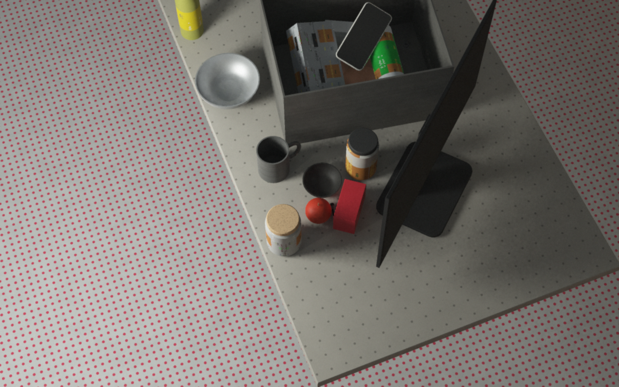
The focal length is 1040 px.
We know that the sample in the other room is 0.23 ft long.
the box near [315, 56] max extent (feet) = 0.5
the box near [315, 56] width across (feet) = 0.4
